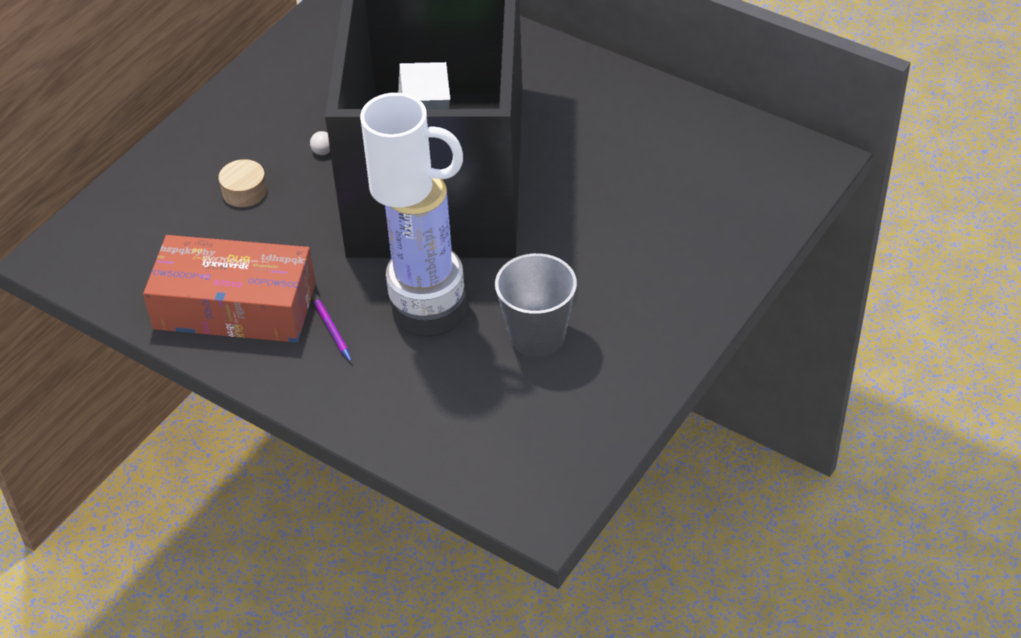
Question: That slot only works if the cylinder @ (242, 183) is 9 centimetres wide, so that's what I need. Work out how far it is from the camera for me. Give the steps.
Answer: Physical size: about 5.2 cm
Endpoints: (221, 187), (264, 179)
Size in the image = sqrt((264 - 221)^2 + (187 - 179)^2) = 44 px
Focal length: about 1720 px
Distance from the camera = focal length * physical size / size in the image = 1720 * 5.2 / 44 = 203.3 cm
